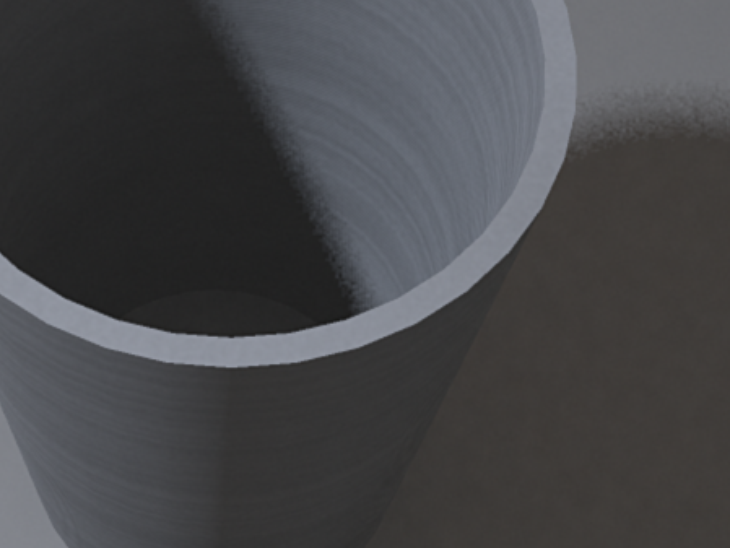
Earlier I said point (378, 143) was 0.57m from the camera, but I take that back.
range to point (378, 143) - 0.284m
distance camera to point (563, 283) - 0.327m
